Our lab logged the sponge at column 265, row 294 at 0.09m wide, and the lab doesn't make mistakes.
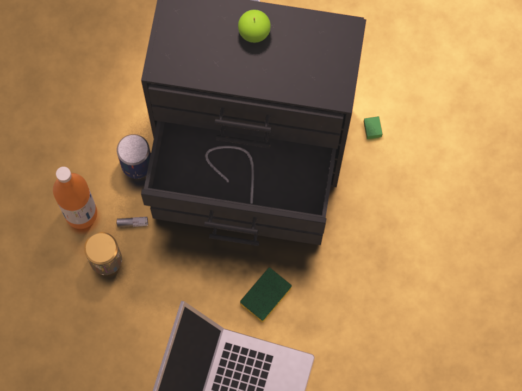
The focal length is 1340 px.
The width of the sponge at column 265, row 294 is 0.09m.
